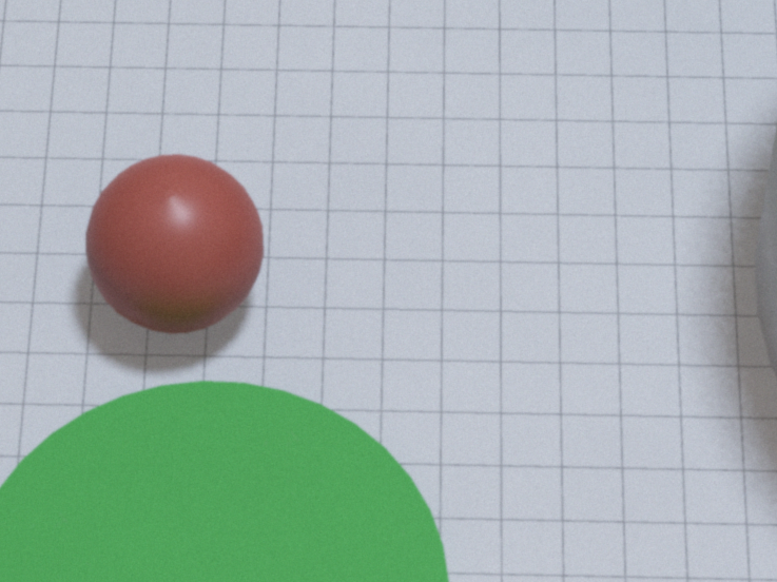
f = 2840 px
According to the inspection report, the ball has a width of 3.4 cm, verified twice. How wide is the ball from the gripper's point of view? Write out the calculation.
Physical size ~ 3.4 cm (given)
There's nothing to calculate: the width is 3.4 cm.
